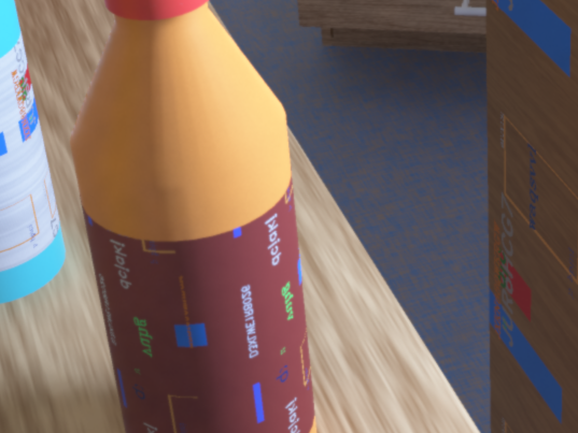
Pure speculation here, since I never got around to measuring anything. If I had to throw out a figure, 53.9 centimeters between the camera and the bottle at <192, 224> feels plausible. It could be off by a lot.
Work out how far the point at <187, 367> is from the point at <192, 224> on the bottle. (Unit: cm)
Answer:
5.2 centimeters
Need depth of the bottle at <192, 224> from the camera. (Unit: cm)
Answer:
42 centimeters
